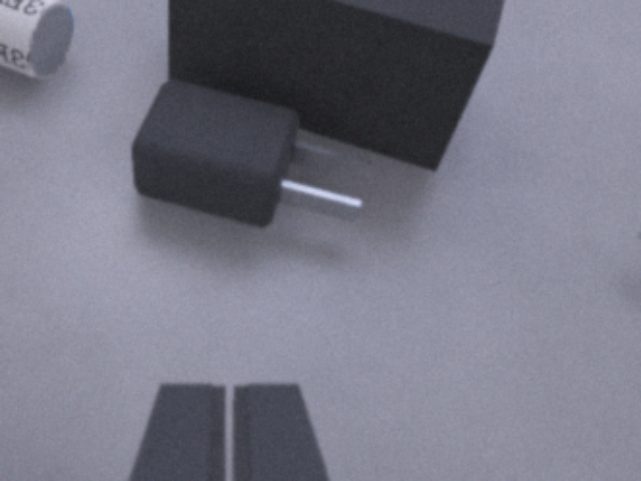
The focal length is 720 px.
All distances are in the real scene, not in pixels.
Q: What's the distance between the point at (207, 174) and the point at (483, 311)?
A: 6.9 cm
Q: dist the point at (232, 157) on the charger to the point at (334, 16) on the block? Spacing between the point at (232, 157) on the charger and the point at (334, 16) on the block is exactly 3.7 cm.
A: 3.7 cm
